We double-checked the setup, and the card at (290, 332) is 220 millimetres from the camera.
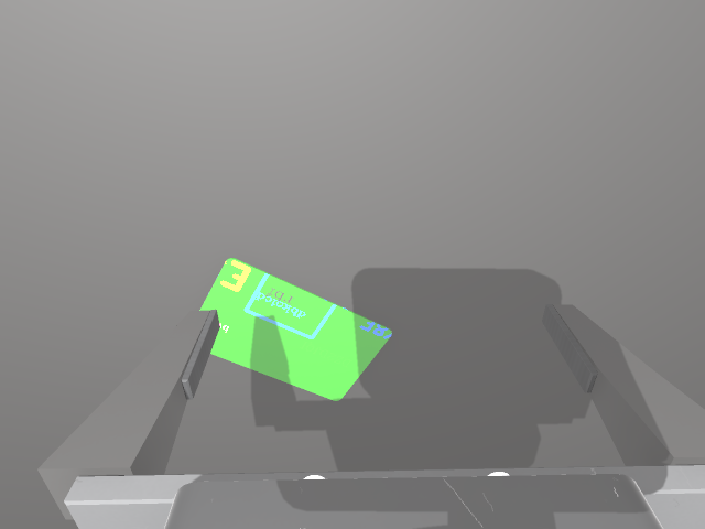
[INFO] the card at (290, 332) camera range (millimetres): 220
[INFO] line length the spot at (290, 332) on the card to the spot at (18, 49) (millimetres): 149
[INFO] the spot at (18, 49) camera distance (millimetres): 154
